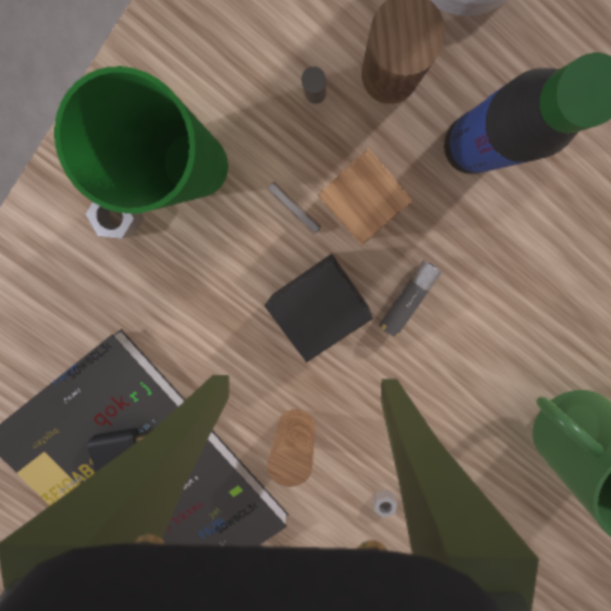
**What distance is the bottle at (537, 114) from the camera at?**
approx. 6.2 inches

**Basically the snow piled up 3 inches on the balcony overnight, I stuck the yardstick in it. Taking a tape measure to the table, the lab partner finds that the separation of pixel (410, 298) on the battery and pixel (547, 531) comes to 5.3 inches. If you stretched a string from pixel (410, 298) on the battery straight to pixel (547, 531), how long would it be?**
5.3 inches

